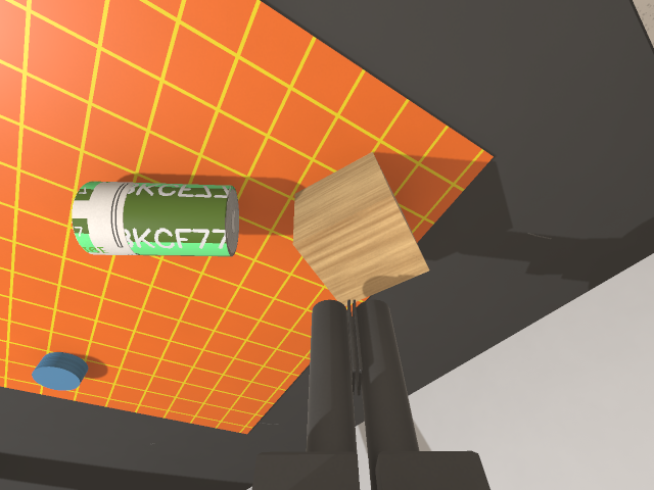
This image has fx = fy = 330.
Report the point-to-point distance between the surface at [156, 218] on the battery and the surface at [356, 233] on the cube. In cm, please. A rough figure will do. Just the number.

8

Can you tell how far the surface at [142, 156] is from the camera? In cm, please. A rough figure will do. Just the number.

15

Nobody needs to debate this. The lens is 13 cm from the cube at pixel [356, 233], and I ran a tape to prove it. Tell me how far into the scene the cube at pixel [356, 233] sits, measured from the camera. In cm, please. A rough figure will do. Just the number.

13

